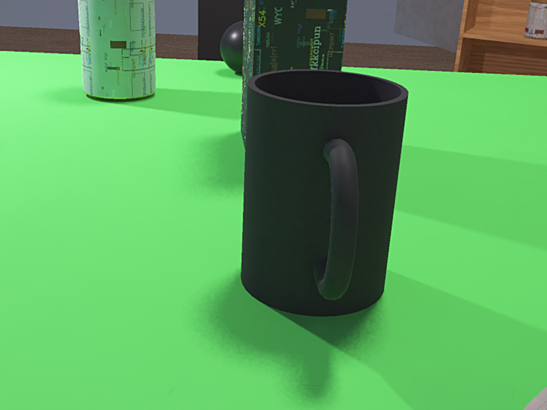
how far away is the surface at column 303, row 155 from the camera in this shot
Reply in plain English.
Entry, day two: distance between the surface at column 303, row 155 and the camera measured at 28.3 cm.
The depth is 28.3 cm.
